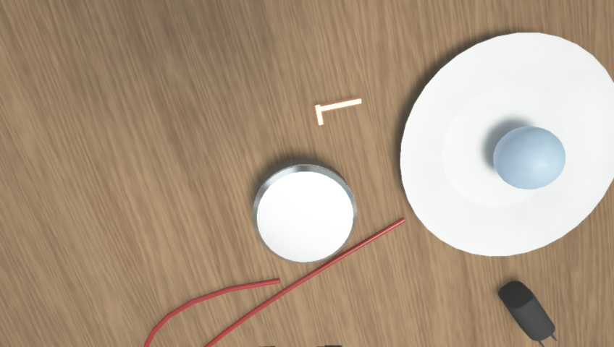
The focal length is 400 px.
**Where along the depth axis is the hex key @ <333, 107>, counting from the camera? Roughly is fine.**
33 centimetres.

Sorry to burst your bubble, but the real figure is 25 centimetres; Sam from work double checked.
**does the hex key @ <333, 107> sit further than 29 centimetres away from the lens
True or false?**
False.

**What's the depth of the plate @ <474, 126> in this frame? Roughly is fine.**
26 centimetres.

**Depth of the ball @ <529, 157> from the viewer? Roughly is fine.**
23 centimetres.

